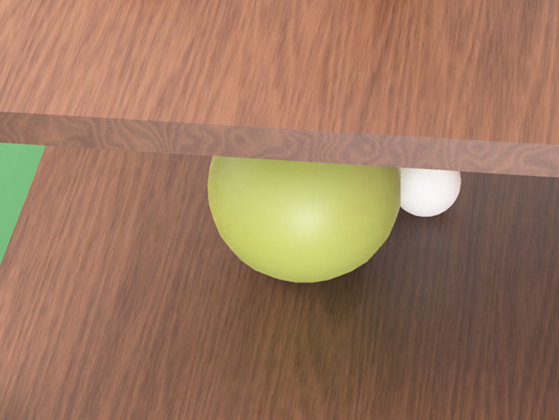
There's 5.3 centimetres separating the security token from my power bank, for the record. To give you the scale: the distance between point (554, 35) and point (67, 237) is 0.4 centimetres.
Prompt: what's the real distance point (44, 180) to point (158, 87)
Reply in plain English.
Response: Around 21 centimetres, point to point.

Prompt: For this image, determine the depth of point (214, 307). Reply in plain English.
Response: I'd estimate 83 centimetres.

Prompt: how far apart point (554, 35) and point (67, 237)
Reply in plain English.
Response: About 25 centimetres, going by the photo. Is 0.4 centimetres a typo?

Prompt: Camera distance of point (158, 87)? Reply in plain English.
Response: It's about 70 centimetres away.

